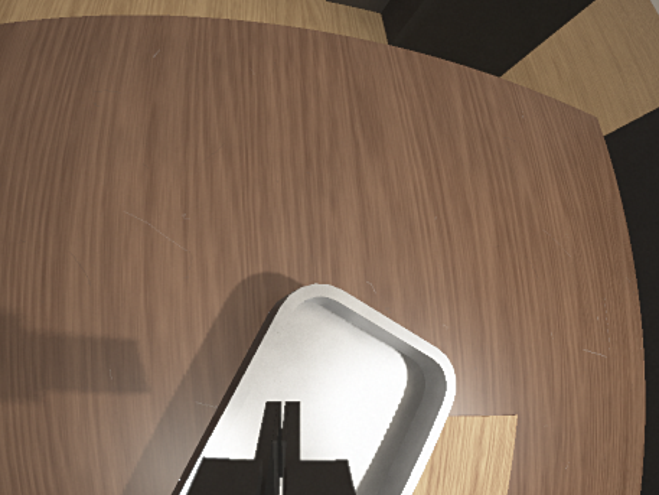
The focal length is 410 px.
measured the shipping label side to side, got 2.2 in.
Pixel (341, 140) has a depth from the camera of 10 in.
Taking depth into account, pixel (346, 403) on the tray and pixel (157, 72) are 8.7 in apart.
